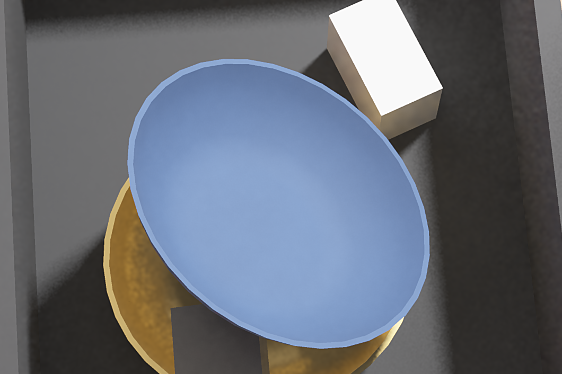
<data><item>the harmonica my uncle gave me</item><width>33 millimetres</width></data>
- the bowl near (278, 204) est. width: 168 millimetres.
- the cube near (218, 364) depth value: 1051 millimetres.
